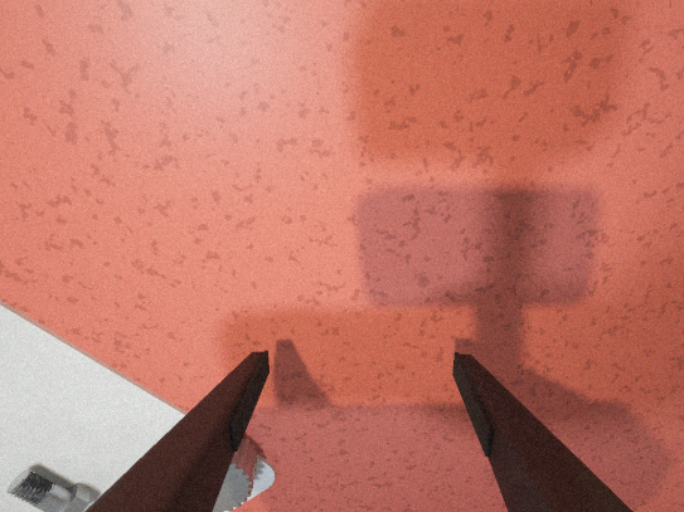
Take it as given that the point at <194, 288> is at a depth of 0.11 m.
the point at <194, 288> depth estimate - 0.11 m
